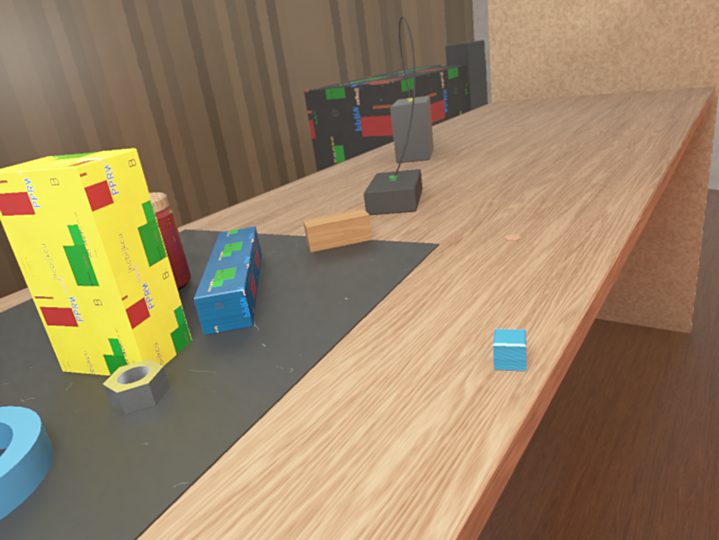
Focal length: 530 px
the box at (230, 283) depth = 504 mm
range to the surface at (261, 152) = 3728 mm
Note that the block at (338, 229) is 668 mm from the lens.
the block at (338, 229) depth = 668 mm
